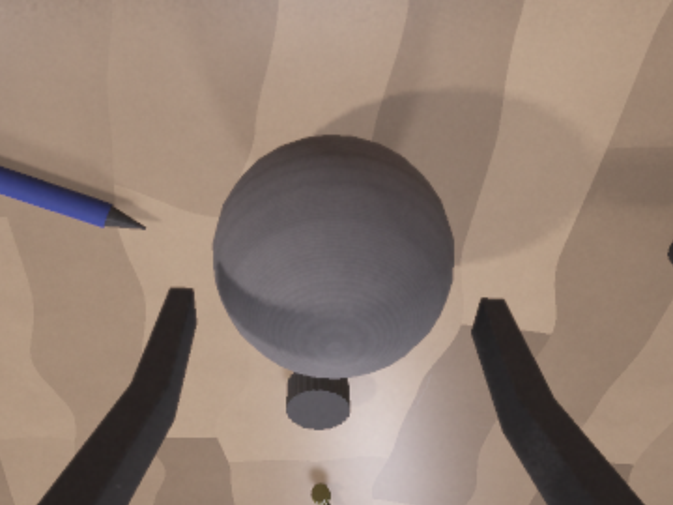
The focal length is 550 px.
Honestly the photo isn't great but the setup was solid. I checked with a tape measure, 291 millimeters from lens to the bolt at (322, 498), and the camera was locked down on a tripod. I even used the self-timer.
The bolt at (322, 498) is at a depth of 291 millimeters.
